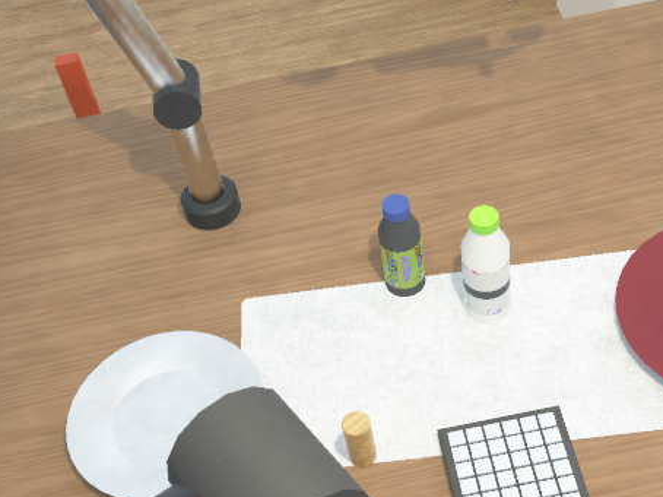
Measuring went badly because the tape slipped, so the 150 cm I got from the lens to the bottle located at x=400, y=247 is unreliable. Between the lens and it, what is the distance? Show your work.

Real size ≈ 4.5 cm
Endpoints: (380, 248), (420, 243)
Size in the image = sqrt((420 - 380)^2 + (248 - 243)^2) = 40 px
Focal length ≈ 1090 px
Distance = focal length * real size / size in the image = 1090 * 4.5 / 40 = 122.6 cm
